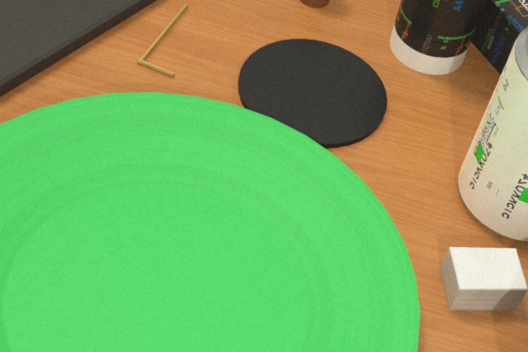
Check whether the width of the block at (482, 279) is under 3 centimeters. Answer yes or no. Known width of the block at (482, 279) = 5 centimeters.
No.
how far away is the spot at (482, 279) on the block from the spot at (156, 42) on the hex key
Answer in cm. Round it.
29 centimeters.
